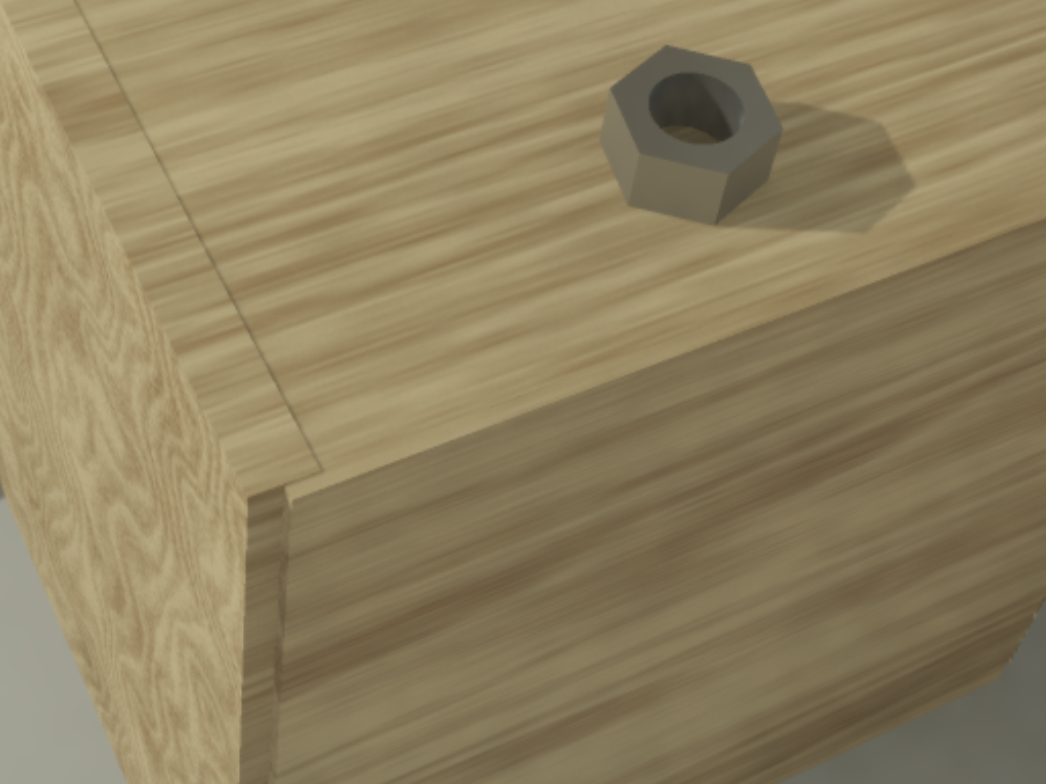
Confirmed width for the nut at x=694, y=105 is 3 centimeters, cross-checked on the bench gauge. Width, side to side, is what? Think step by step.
True size = 3.0 cm (given)
There's nothing to calculate: the width is 3.0 cm.
